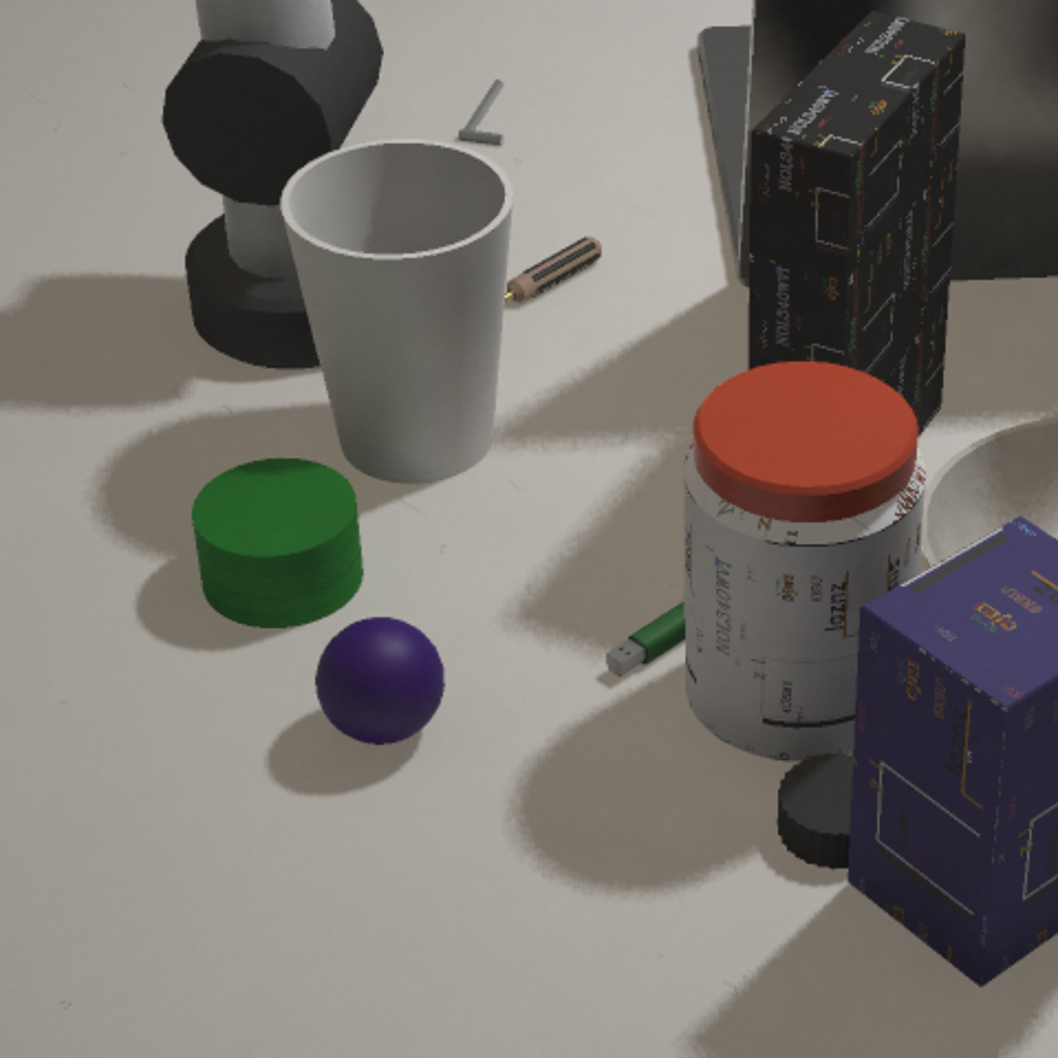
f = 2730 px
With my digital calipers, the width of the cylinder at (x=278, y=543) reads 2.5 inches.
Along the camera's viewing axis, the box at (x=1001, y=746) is 35.5 inches out.
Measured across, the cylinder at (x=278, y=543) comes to 2.5 inches.
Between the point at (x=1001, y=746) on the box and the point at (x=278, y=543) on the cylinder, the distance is 13.7 inches.
